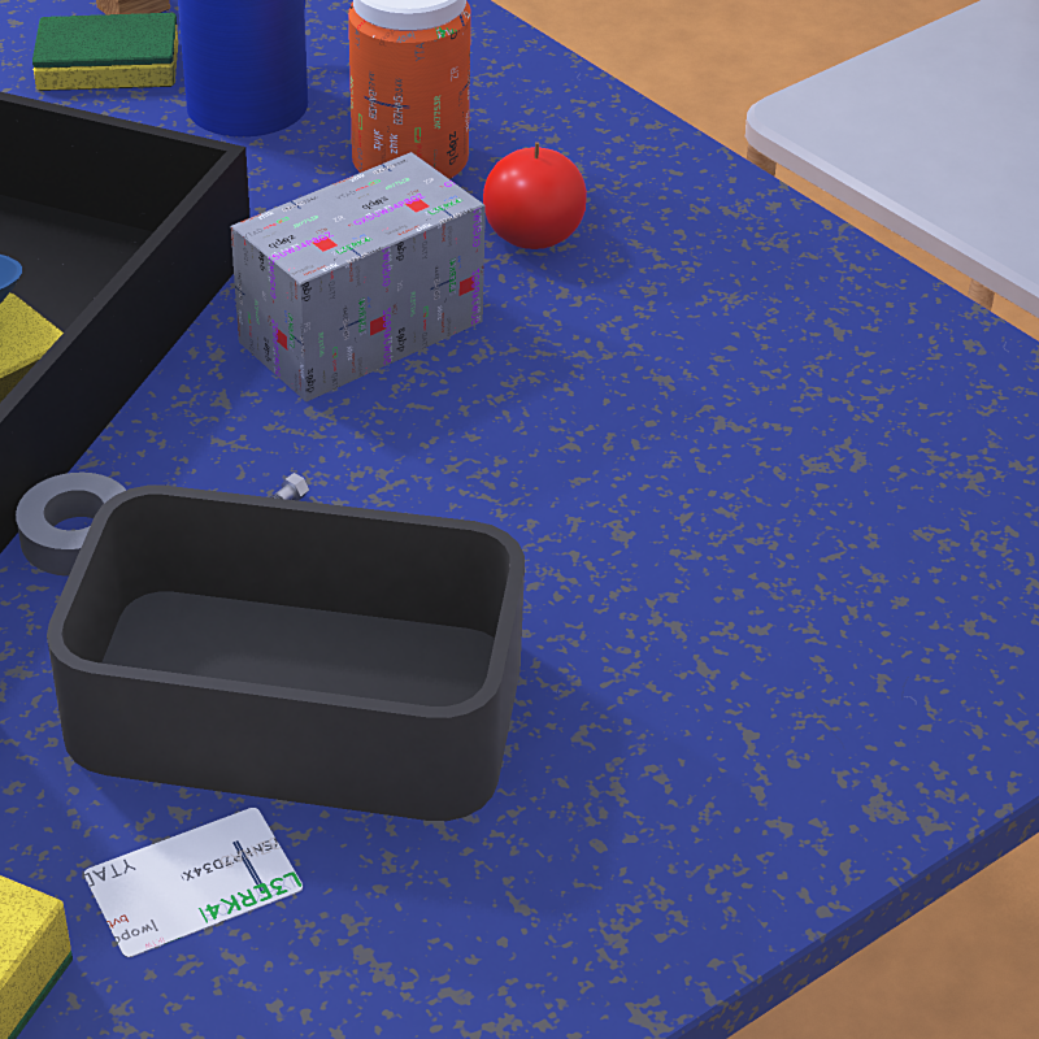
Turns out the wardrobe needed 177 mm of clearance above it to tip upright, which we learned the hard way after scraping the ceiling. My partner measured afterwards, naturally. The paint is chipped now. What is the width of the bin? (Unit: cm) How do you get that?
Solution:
Depth ≈ 103.1 cm
Edges: (263, 796), (304, 502)
Size in the image = sqrt((304 - 263)^2 + (796 - 502)^2) = 297 px
Focal length ≈ 2170 px
True size = depth * size in the image / focal length = 103.1 * 297 / 2170 = 14.1 cm
